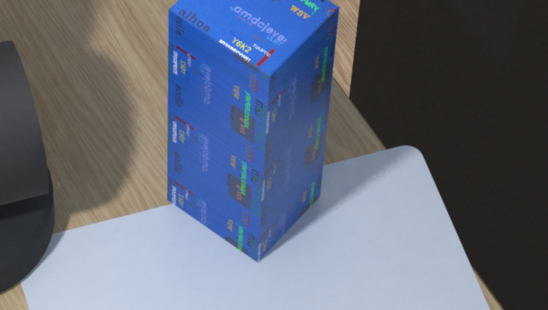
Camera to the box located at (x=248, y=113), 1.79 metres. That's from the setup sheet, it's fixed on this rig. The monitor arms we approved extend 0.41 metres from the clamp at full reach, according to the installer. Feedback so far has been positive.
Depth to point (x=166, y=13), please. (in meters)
The depth is 2.08 metres.
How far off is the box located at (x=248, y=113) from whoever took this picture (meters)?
Using the given value, 1.79 metres.
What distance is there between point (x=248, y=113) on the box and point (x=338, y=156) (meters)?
Straight line: 0.23 metres.
